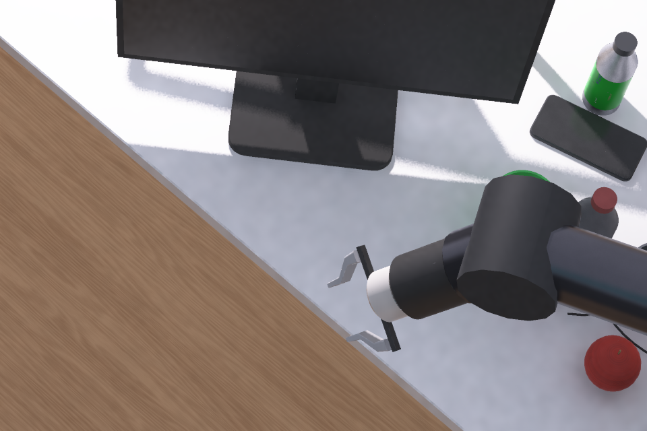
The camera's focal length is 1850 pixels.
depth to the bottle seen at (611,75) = 2.43 meters.
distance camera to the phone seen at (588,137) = 2.5 meters.
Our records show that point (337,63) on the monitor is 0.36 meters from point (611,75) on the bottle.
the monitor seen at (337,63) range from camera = 2.35 meters.
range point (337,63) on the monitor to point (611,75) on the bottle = 0.36 meters.
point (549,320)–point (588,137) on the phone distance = 0.27 meters.
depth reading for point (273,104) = 2.45 meters.
